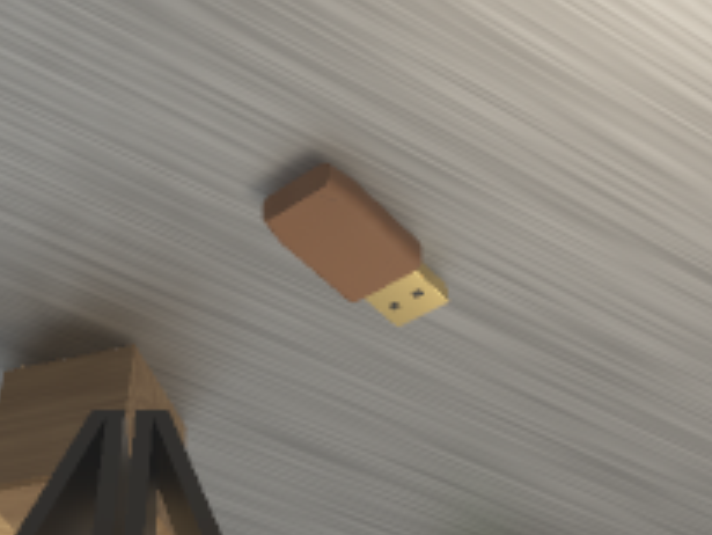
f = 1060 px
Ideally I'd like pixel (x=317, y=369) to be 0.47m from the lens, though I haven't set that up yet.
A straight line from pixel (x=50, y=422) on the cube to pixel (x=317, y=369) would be 0.06m long.
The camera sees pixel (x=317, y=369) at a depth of 0.23m.
